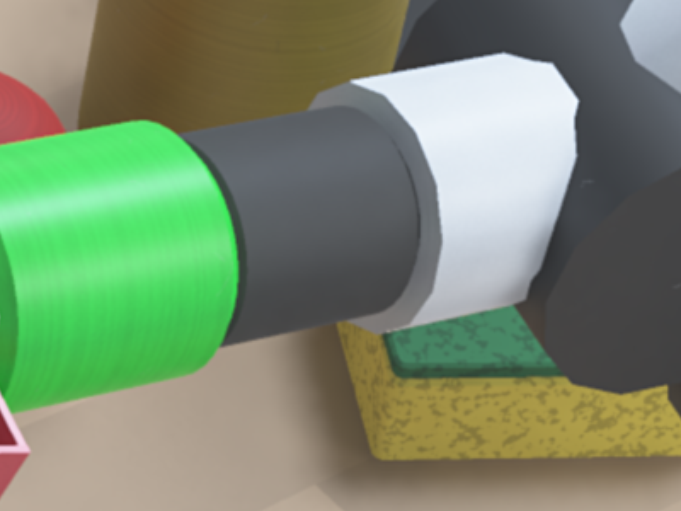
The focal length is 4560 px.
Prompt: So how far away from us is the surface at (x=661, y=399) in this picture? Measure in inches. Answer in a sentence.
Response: The surface at (x=661, y=399) is at a depth of 49.9 in.

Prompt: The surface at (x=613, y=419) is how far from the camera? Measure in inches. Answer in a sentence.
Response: The depth of the surface at (x=613, y=419) is 50 in.

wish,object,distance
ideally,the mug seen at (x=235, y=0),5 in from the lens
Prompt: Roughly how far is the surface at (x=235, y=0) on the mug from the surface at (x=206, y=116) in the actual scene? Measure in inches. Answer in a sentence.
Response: The 3D distance between the surface at (x=235, y=0) on the mug and the surface at (x=206, y=116) comes to 1.7 in.

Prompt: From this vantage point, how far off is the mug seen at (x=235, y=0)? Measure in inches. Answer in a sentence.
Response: The mug seen at (x=235, y=0) is at a depth of 49.8 in.

